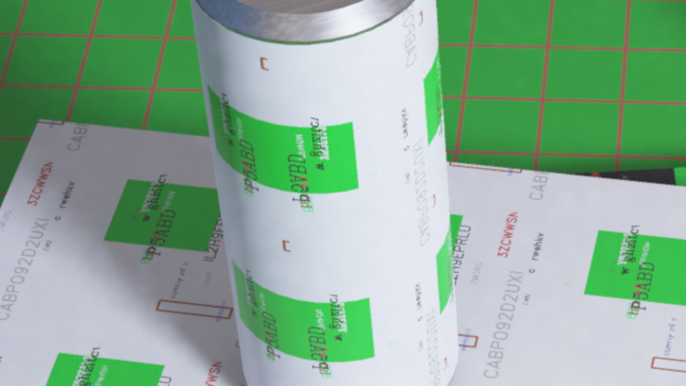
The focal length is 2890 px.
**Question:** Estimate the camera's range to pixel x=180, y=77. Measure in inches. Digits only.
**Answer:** 34

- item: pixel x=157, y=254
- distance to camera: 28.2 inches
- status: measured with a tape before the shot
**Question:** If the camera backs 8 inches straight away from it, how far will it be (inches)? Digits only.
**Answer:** 36.2

